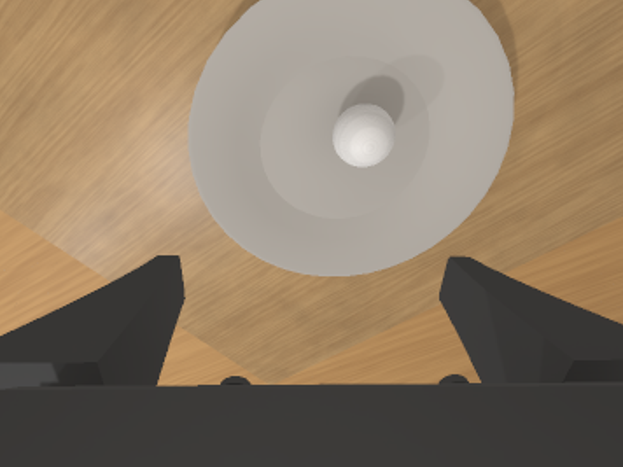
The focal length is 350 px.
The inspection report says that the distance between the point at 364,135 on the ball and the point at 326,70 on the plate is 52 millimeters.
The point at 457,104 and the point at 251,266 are 209 millimeters apart.
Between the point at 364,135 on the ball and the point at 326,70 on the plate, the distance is 52 millimeters.
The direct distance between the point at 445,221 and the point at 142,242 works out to 250 millimeters.
